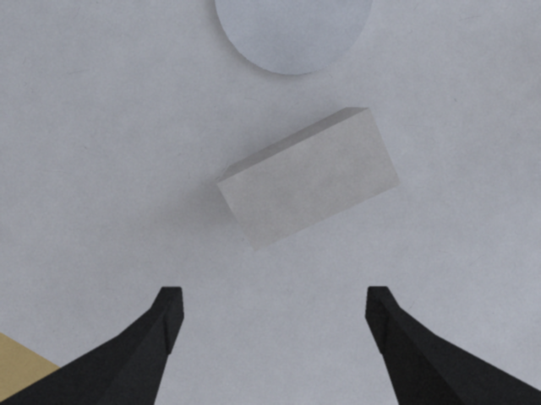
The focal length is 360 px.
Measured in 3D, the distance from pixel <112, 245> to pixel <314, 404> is 22.5 centimeters.
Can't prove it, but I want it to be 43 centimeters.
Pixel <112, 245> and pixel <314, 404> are 22.5 centimeters apart.
